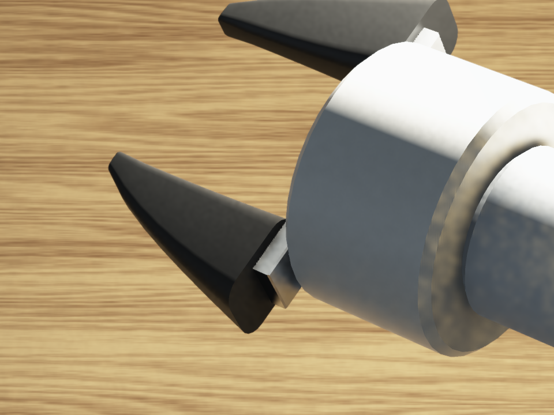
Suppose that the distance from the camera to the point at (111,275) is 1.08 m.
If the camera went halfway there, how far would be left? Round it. 0.54 m.
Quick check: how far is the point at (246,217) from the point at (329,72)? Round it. About 0.06 m.
